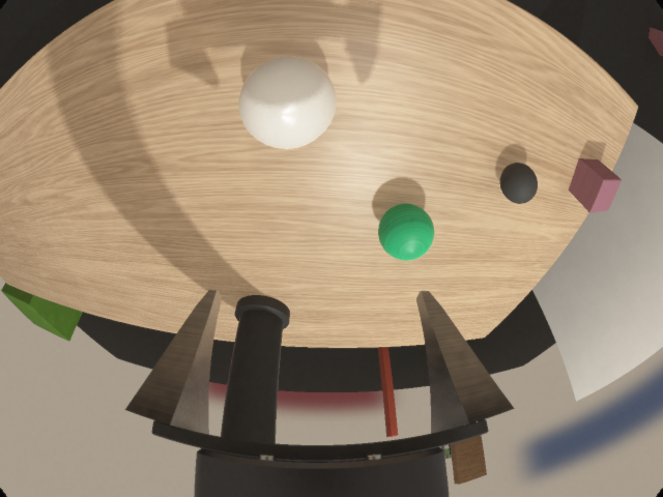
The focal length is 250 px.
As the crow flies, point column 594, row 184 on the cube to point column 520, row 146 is 11.9 cm.
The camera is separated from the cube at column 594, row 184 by 17.7 cm.
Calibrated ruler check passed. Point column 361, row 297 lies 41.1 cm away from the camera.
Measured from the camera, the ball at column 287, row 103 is 13.7 cm away.
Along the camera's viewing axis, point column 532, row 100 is 17.7 cm out.
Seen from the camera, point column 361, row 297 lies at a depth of 41.1 cm.
